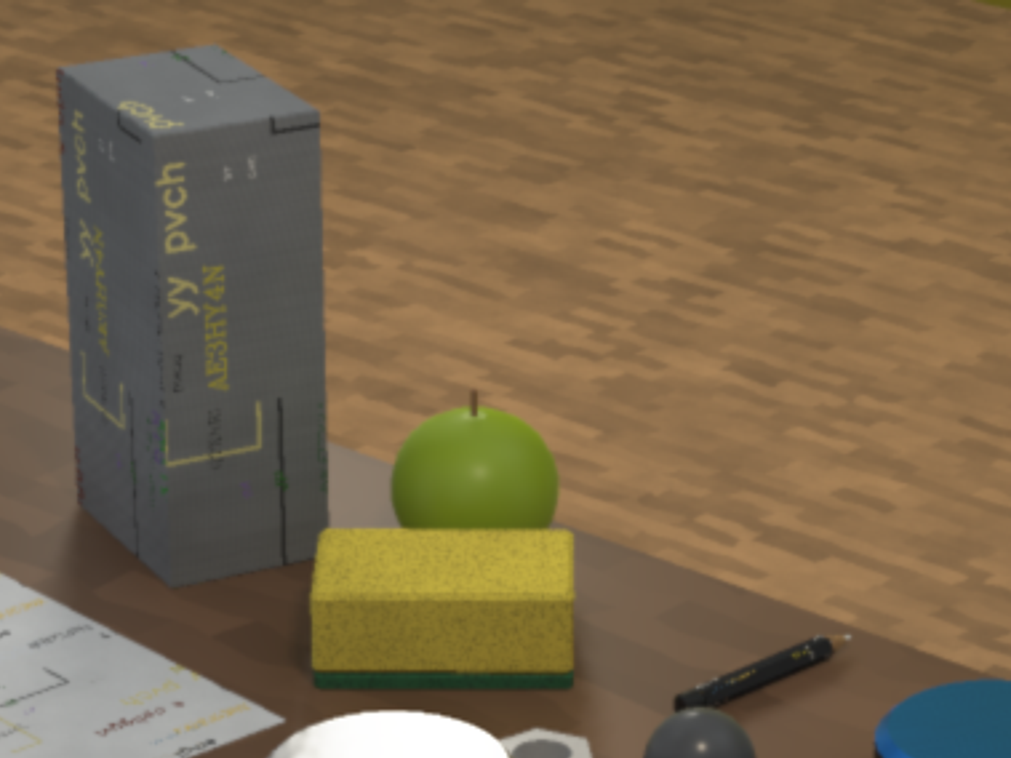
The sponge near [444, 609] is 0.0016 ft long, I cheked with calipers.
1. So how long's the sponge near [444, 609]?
It looks closer to 0.3 ft, so I'd double-check that 0.0016 ft.
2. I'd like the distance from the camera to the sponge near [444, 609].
4.9 ft
